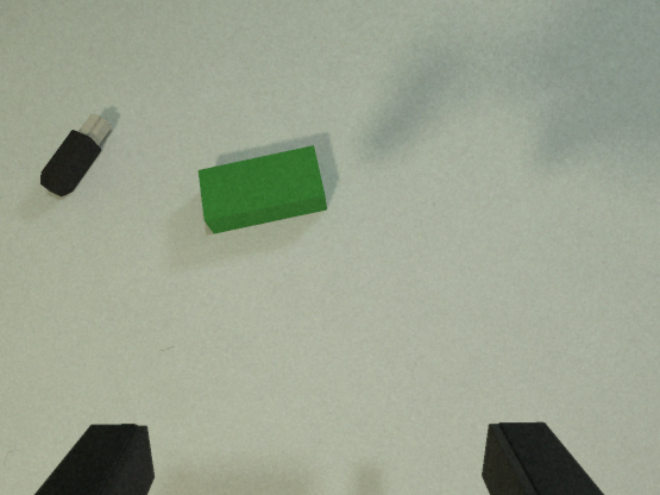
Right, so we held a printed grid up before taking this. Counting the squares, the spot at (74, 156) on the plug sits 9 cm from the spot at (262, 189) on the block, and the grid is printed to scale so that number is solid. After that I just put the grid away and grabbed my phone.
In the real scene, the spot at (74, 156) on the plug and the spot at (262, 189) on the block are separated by 9 cm, point to point.
